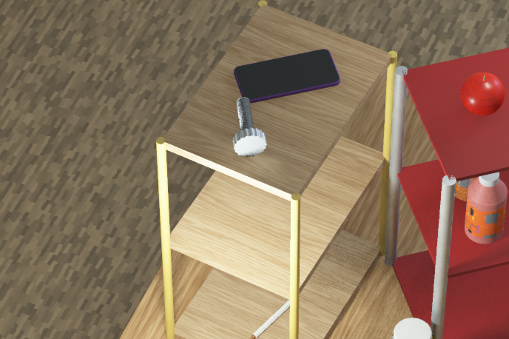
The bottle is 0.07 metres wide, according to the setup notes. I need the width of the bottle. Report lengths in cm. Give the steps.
True size ≈ 7.0 cm (your figure)
There's nothing to calculate: the width is 7.0 cm.
